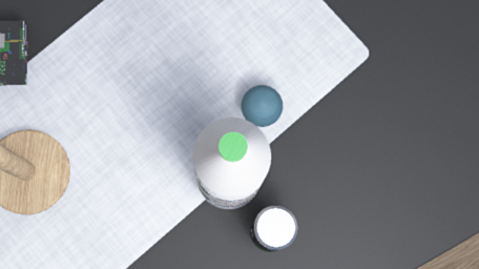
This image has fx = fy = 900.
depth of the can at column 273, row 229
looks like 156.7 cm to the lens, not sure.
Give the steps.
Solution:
Real size ≈ 5.6 cm
Edges: (250, 229), (296, 229)
Size in pixels = 296 - 250 = 46 px
Depth = focal length × real size / size in pixels = 900 × 5.6 / 46 = 109.6 cm
